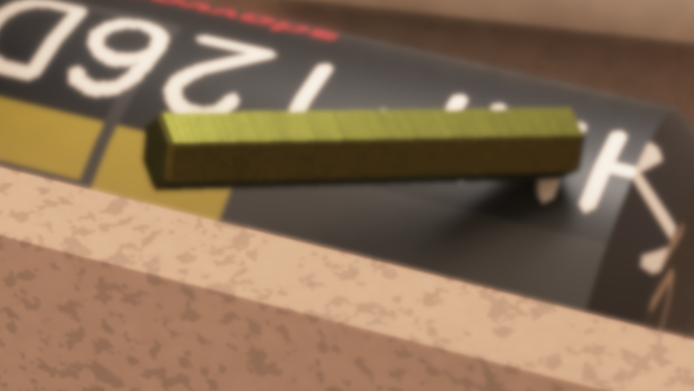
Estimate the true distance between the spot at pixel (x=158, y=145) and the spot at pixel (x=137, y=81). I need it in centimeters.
4.1 cm
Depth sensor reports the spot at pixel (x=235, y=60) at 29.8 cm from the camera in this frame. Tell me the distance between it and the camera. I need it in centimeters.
29.8 cm
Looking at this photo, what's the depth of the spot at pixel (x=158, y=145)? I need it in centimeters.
25.5 cm
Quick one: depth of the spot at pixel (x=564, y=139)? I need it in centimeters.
27.4 cm
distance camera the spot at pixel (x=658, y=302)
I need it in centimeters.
28.4 cm
